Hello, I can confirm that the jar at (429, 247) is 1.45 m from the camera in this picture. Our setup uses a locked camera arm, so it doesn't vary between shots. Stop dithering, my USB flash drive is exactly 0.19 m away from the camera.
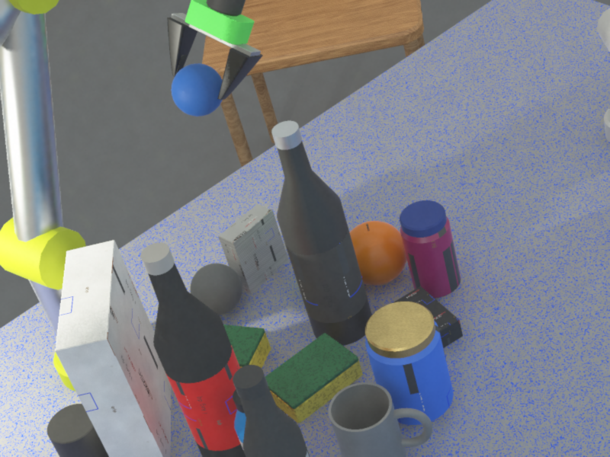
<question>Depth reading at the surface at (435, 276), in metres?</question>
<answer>1.48 m</answer>
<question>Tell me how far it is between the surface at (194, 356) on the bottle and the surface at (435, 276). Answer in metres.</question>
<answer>0.36 m</answer>
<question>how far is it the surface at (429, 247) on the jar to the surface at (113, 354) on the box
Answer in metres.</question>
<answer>0.41 m</answer>
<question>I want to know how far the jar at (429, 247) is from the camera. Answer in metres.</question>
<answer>1.45 m</answer>
